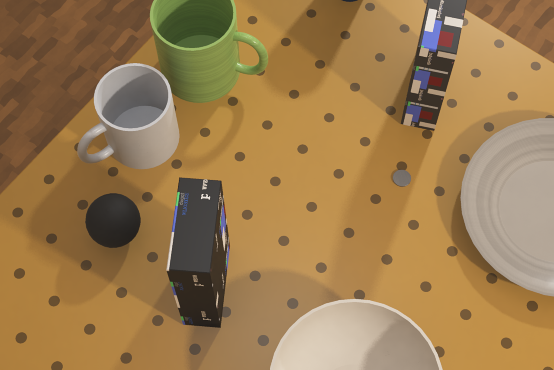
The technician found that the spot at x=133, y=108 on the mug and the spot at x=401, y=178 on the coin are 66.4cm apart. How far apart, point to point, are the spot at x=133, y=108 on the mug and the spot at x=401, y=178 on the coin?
66.4cm
